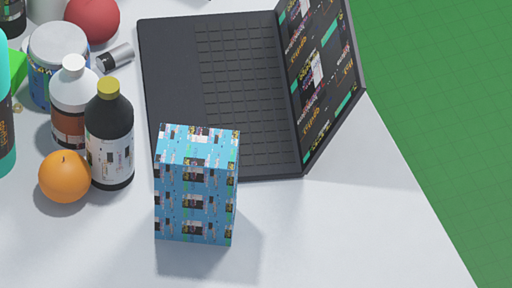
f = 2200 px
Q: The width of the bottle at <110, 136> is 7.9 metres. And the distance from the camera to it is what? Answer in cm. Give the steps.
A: 7.9 metres can't be right, so I'll go by the picture.
Physical span ≈ 6.4 cm
Edge pixels: (85, 134), (134, 133)
Apparent span = sqrt((134 - 85)^2 + (134 - 133)^2) = 49 px
Distance = focal length * physical span / apparent span = 2200 * 6.4 / 49 = 287.3 cm
